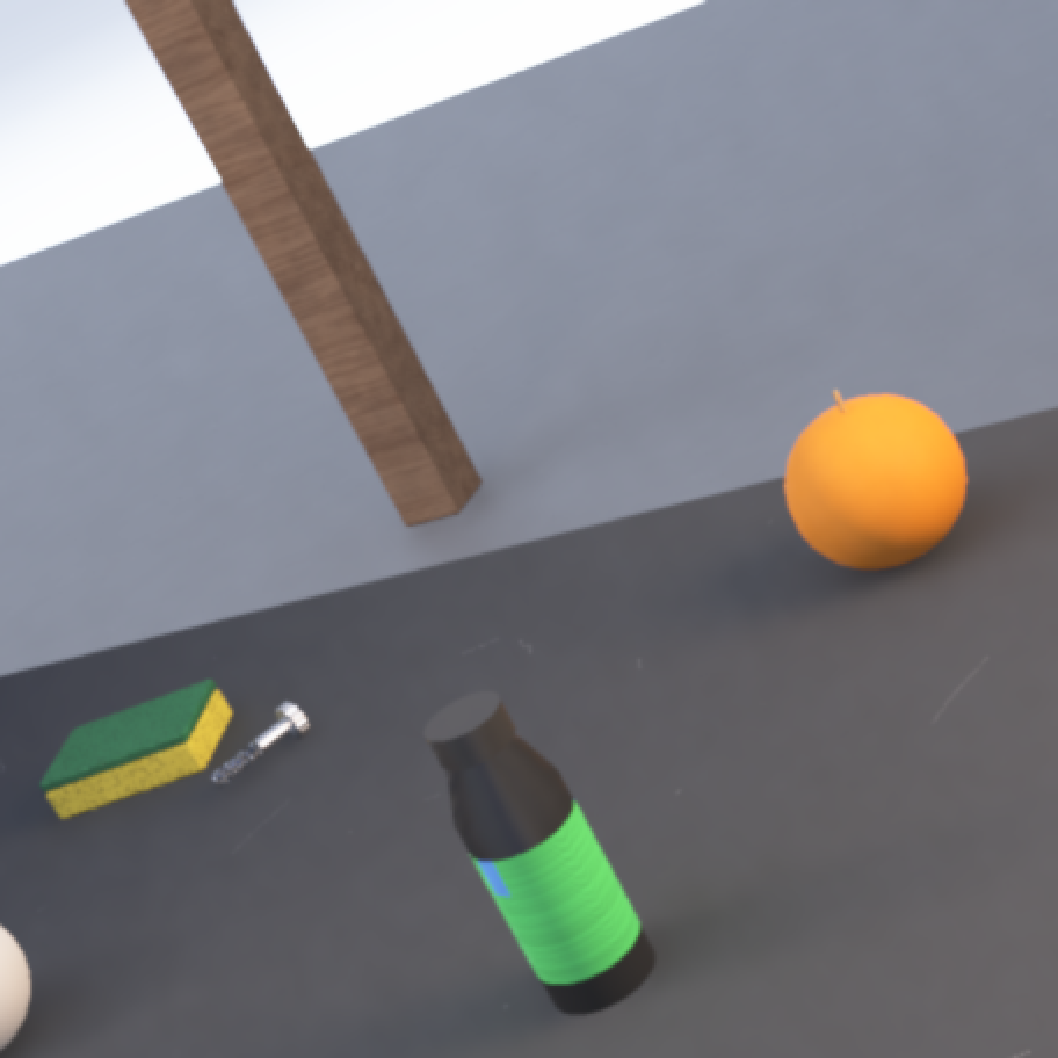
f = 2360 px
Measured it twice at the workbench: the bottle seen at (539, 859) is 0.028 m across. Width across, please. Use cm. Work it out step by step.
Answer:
Actual size = 2.8 cm (from the question)
No estimate is needed, so the answer is 2.8 cm.
